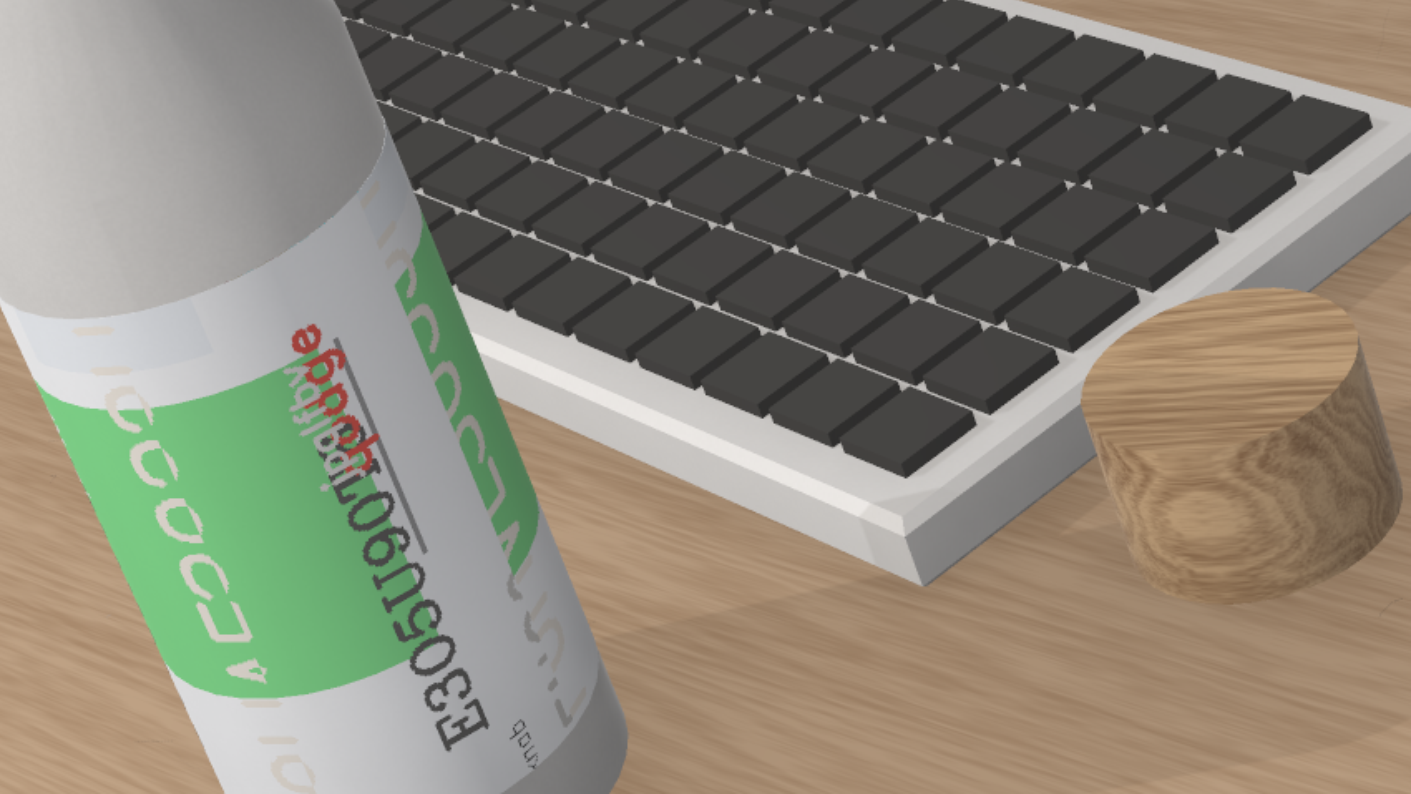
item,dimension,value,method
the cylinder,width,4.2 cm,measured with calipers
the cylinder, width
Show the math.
Physical span ≈ 4.2 cm (given)
No estimate is needed, so the answer is 4.2 cm.
